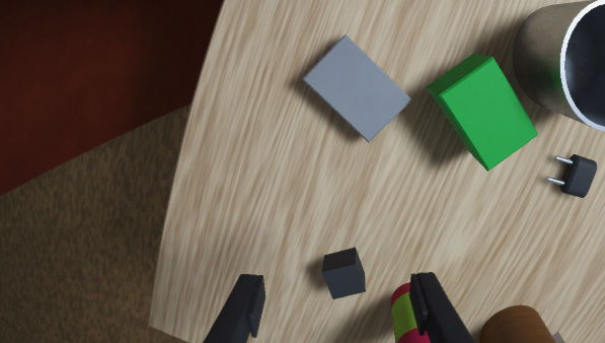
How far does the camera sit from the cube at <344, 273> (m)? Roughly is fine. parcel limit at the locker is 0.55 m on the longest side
It's 0.32 m away.
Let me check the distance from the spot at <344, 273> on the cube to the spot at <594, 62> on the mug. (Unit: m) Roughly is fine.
It comes to 0.27 m.
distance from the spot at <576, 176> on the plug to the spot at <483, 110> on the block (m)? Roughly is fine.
0.12 m
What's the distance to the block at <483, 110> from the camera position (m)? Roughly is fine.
Depth: 0.25 m.
